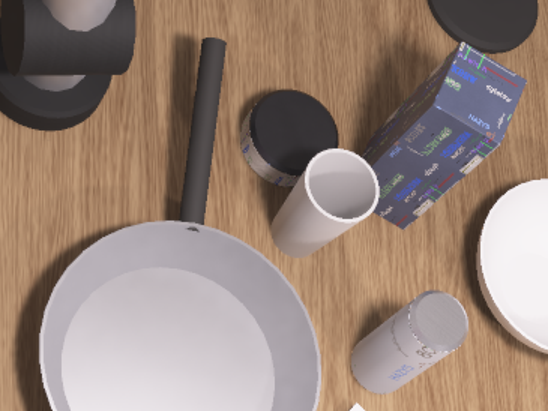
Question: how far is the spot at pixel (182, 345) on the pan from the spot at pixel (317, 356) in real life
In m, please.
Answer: 0.11 m

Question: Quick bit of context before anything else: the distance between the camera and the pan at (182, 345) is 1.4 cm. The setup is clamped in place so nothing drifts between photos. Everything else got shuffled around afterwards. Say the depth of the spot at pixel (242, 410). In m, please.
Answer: 1.39 m

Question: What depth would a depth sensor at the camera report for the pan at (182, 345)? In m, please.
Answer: That 1.4 cm doesn't fit this picture. I'd estimate 1.4 m.

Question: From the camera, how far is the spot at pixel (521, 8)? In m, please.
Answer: 1.64 m

